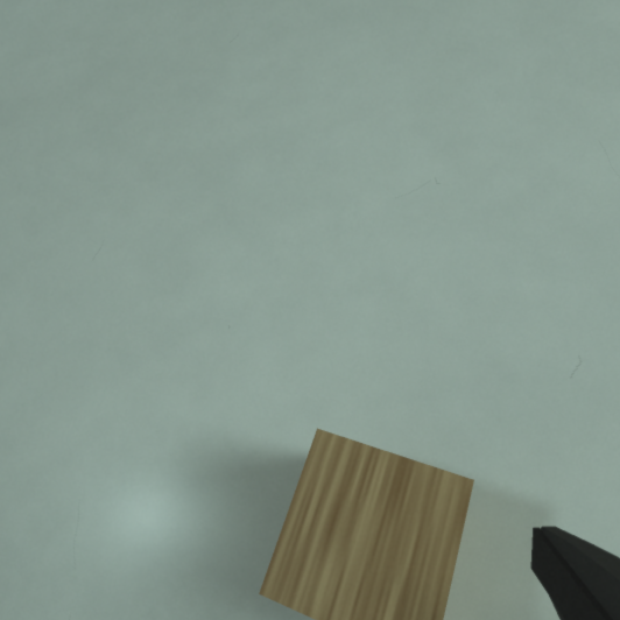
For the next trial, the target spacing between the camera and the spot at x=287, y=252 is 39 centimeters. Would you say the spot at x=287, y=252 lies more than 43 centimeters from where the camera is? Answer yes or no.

no

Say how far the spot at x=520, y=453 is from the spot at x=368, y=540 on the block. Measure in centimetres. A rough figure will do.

roughly 10 centimeters

